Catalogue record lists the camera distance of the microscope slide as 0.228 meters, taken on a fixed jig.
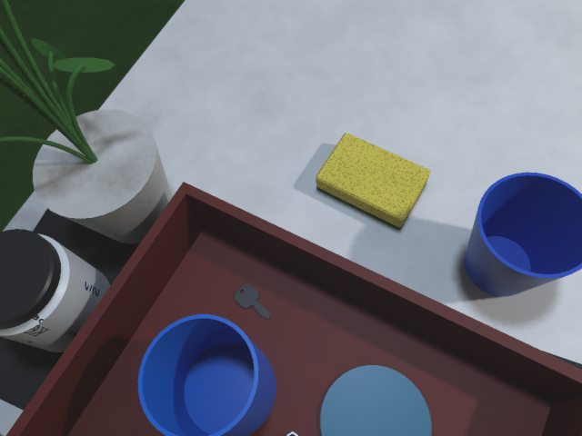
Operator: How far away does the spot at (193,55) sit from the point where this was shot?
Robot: 0.613 meters
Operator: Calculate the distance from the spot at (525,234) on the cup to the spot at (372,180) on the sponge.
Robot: 0.152 meters
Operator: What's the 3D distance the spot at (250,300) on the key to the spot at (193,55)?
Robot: 0.335 meters
